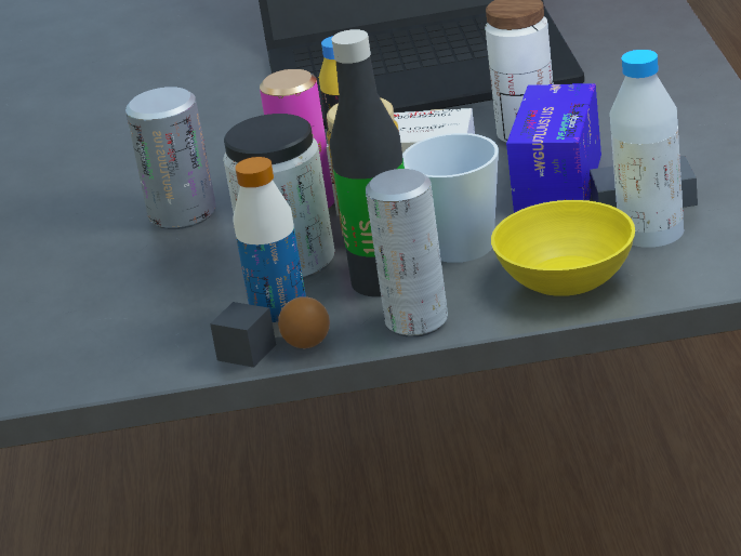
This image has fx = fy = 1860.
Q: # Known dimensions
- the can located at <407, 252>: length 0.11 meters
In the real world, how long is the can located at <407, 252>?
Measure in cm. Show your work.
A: Real size = 11.0 cm (your figure)
So the length is 11.0 cm.
